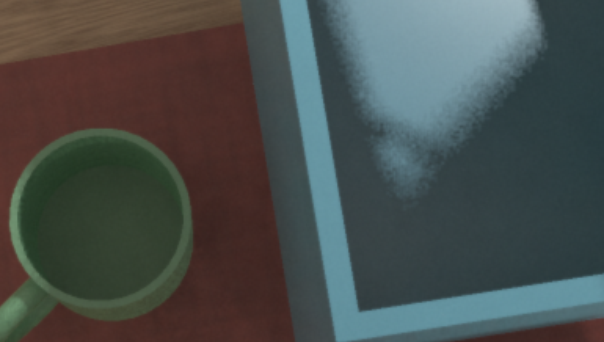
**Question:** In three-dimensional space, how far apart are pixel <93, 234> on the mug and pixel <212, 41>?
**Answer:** 3.9 inches

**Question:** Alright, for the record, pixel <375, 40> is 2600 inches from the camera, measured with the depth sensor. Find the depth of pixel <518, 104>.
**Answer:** 30.1 inches

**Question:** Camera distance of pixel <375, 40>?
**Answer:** It looks closer to 30.1 inches, so I'd double-check that 2600 inches.

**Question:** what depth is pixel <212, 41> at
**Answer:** 30.1 inches

